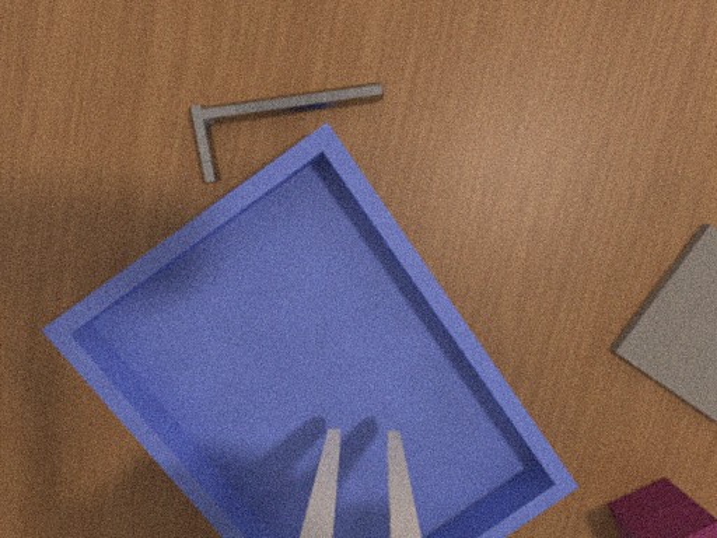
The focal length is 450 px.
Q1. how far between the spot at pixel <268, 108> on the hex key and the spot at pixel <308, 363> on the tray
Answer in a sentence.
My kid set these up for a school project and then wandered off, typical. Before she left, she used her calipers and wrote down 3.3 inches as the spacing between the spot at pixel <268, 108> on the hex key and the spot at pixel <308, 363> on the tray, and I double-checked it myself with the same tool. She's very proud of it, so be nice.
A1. A string stretched from the spot at pixel <268, 108> on the hex key to the spot at pixel <308, 363> on the tray would measure 3.3 inches.

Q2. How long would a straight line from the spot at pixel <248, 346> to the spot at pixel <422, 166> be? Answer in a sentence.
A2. From the spot at pixel <248, 346> to the spot at pixel <422, 166> it is 3.3 inches.

